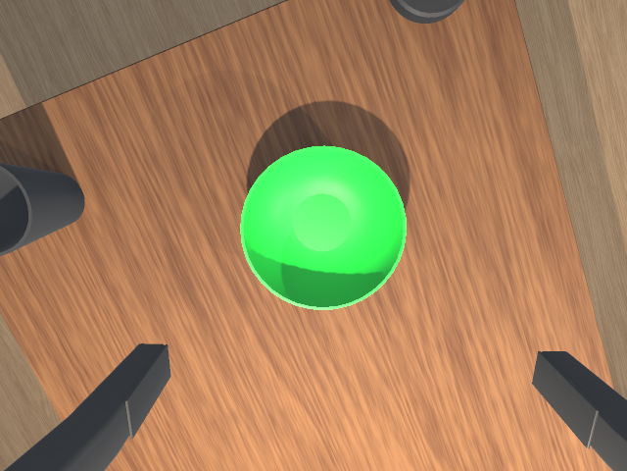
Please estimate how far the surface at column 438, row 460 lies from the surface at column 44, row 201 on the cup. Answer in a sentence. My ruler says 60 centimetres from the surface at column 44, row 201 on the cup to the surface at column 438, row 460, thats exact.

Going straight from the surface at column 44, row 201 on the cup to the surface at column 438, row 460 covers 60 centimetres.

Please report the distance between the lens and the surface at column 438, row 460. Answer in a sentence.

In camera coordinates, the surface at column 438, row 460 has a depth of 53.9 centimetres.

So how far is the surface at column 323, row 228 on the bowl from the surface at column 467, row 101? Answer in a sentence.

The direct distance between the surface at column 323, row 228 on the bowl and the surface at column 467, row 101 works out to 23.1 centimetres.

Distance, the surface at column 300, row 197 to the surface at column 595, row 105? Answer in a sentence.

From the surface at column 300, row 197 to the surface at column 595, row 105 it is 111.9 centimetres.

